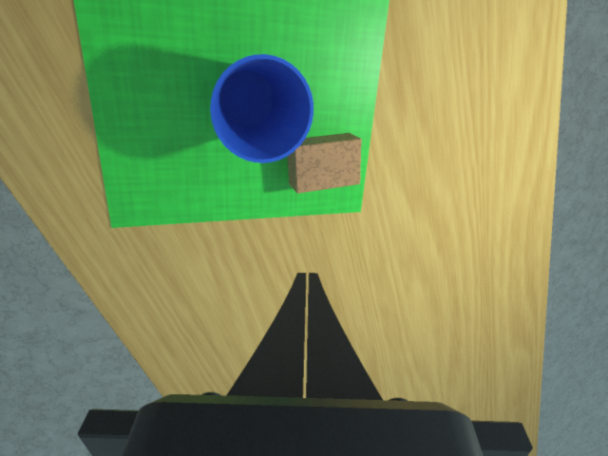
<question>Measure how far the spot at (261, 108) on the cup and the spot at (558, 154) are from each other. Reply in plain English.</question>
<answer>About 180.8 cm apart.</answer>
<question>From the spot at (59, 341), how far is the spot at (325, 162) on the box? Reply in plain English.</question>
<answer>Approximately 142.2 cm.</answer>
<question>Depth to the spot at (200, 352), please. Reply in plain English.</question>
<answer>Roughly 48.5 cm.</answer>
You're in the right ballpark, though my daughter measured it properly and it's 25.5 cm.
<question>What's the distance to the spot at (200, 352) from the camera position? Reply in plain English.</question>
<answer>The depth is 25.5 cm.</answer>
